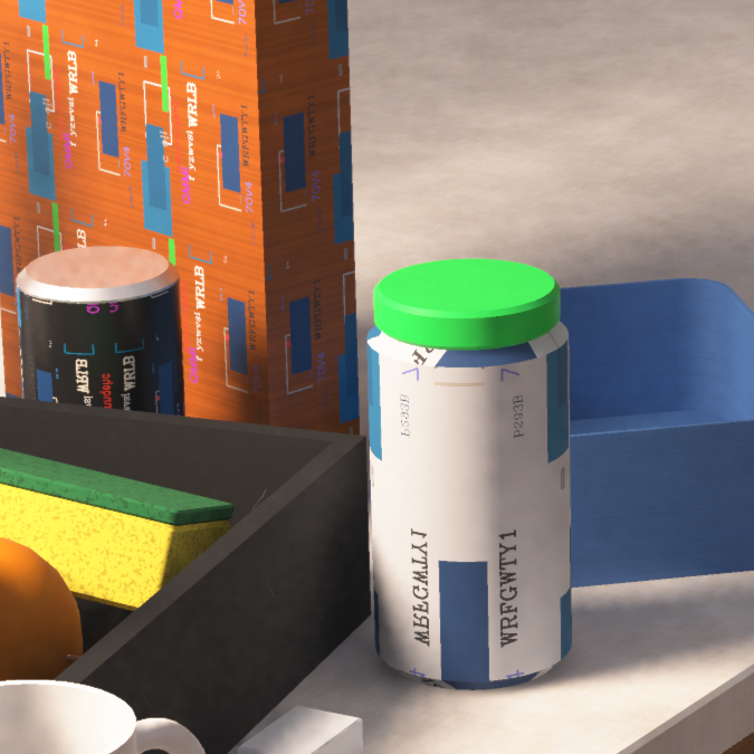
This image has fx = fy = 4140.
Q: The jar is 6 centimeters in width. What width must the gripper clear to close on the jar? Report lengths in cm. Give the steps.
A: Physical size = 6.0 cm (as stated)
So the width is 6.0 cm.
